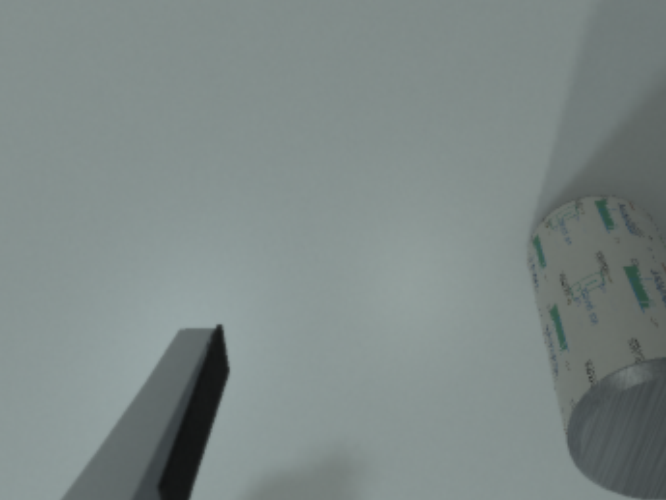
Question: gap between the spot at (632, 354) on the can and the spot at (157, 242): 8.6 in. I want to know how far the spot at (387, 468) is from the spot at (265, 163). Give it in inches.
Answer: Around 7.6 in

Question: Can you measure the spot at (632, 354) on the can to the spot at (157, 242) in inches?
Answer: 8.6 in

